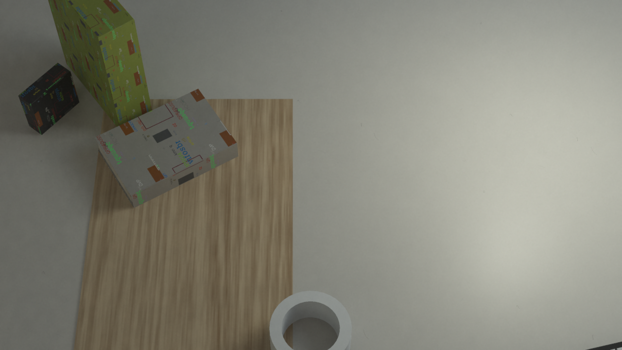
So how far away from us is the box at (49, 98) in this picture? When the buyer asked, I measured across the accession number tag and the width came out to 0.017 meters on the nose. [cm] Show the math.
Physical size ≈ 8.9 cm
Edge pixels: (26, 118), (72, 78)
Size in the image = √((72 − 26)² + (118 − 78)²) = 61 px
Focal length ≈ 1050 px
Depth = focal length × physical size / size in the image = 1050 × 8.9 / 61 = 153.2 cm
